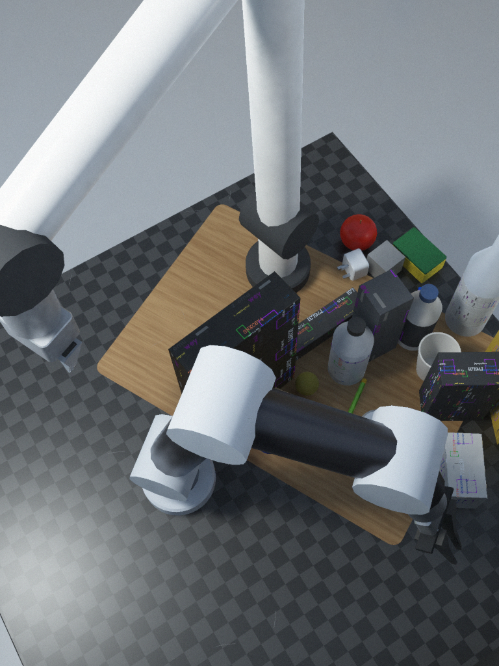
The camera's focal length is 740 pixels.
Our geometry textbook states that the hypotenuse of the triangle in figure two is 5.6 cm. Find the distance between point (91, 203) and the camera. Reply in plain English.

Somewhere near 230.5 cm.

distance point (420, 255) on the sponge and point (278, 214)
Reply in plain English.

34.8 cm or so.

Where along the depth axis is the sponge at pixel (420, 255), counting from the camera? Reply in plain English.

Close to 142 cm.

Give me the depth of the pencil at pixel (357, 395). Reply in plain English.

Somewhere near 133.1 cm.

